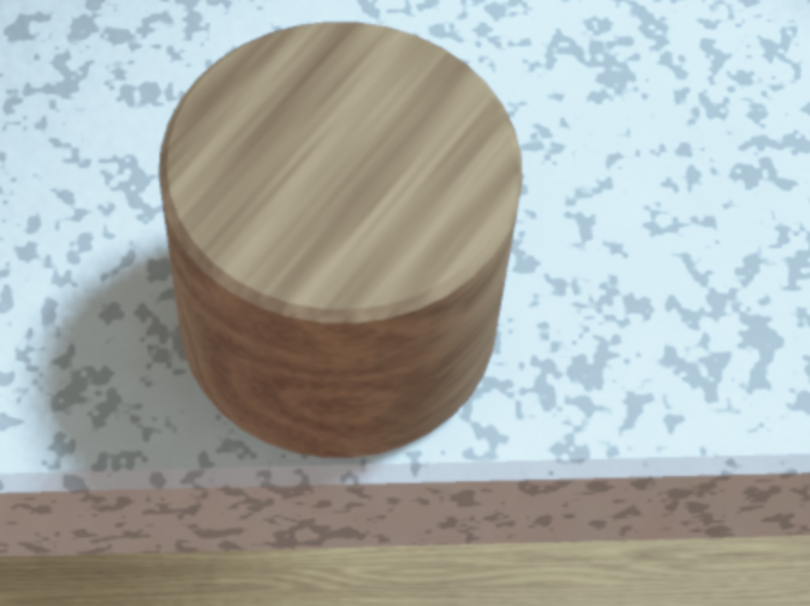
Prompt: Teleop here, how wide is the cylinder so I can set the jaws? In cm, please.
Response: It measures about 4.3 cm.

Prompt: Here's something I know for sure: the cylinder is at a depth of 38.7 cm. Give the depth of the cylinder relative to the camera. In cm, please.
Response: It's 38.7 cm away.

